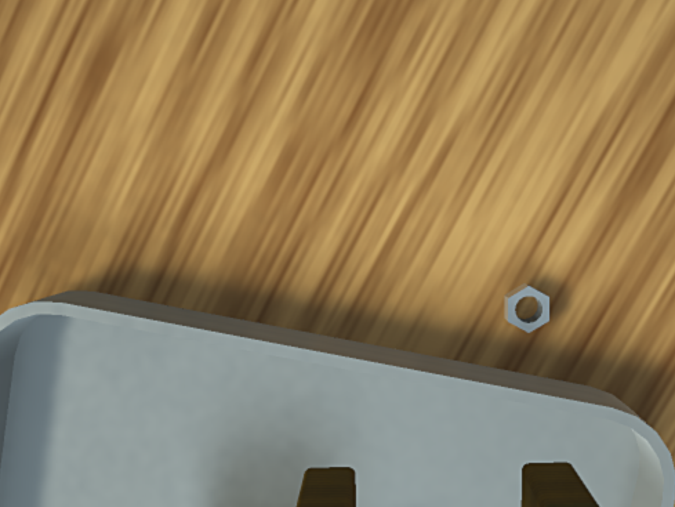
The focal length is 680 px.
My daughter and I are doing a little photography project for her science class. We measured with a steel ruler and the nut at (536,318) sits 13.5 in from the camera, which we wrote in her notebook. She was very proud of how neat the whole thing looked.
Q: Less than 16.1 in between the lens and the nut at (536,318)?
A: yes
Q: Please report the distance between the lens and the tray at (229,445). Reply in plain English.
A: The depth is 14.4 in.
